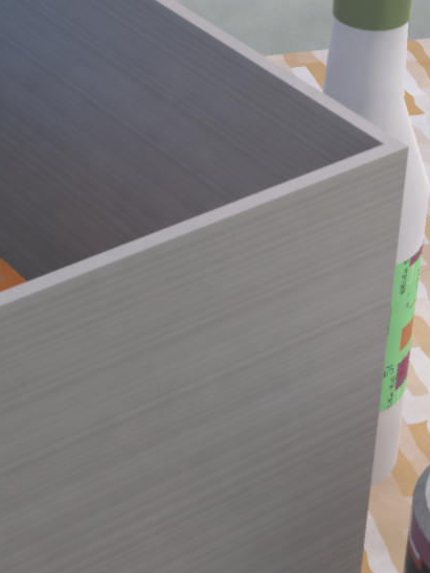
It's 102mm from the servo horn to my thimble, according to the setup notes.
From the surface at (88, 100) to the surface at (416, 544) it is 238mm.
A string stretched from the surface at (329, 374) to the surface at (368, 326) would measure 22mm.
